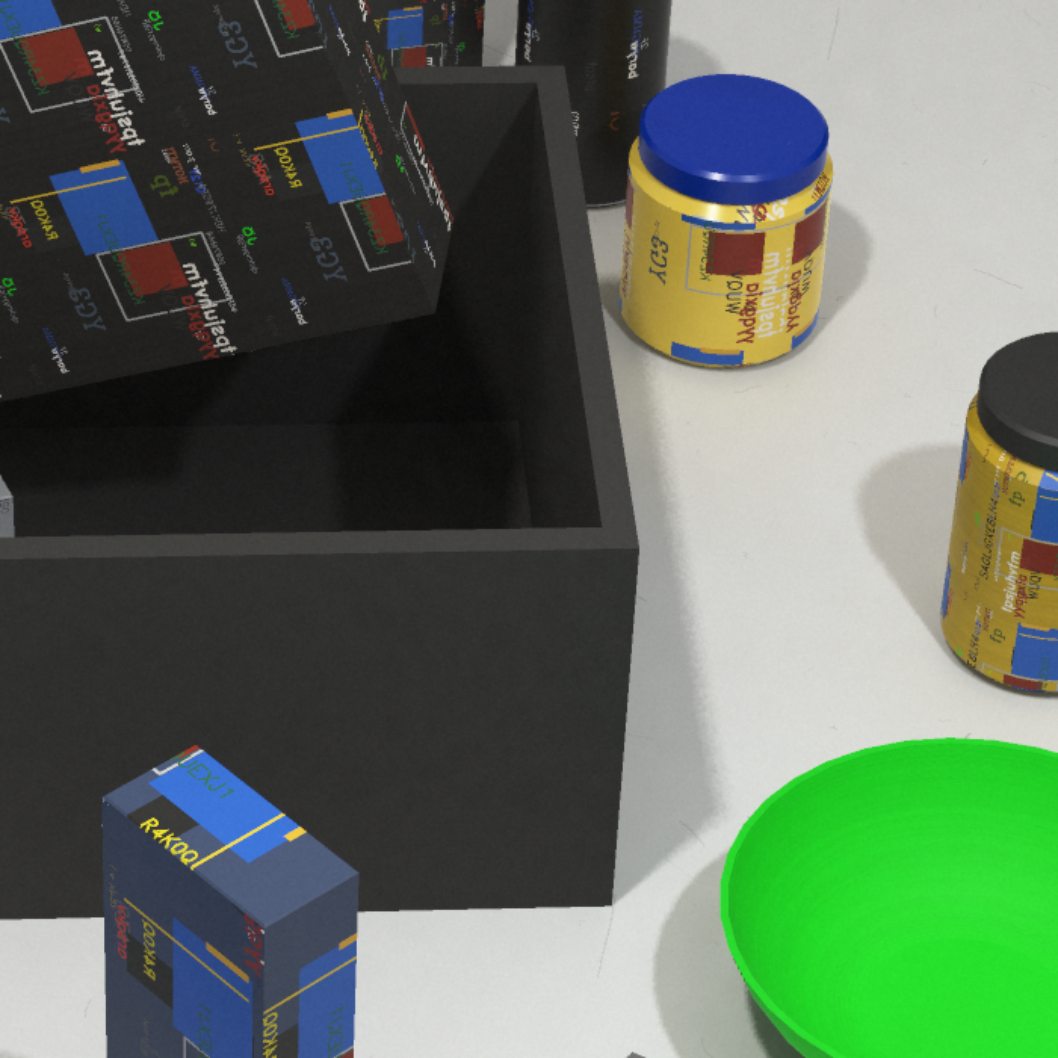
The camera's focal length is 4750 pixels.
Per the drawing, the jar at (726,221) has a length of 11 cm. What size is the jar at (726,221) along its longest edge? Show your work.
True span = 11.0 cm (your figure)
So the length is 11.0 cm.
